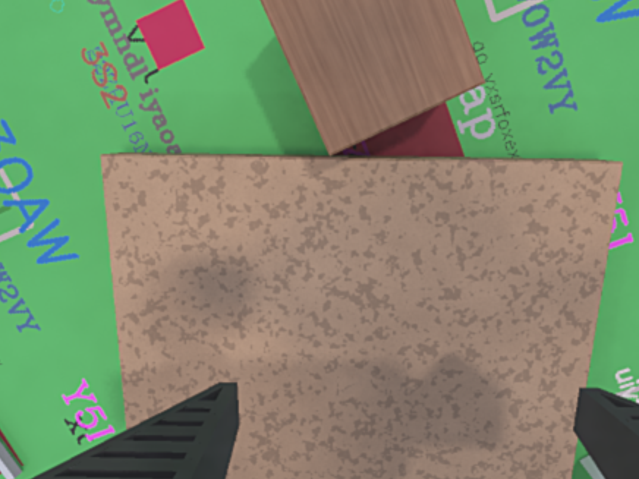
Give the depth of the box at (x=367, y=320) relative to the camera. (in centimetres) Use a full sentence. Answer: Relative to the camera, the box at (x=367, y=320) sits at a depth of 17.6 centimeters.
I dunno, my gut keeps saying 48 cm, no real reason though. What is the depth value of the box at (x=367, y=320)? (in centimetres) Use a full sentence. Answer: The camera is separated from the box at (x=367, y=320) by 17.6 centimeters.
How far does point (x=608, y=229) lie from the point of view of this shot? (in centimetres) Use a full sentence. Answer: The camera is separated from point (x=608, y=229) by 16.5 centimeters.
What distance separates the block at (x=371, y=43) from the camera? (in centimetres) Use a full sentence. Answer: The distance between the lens and the block at (x=371, y=43) is 12.7 centimeters.
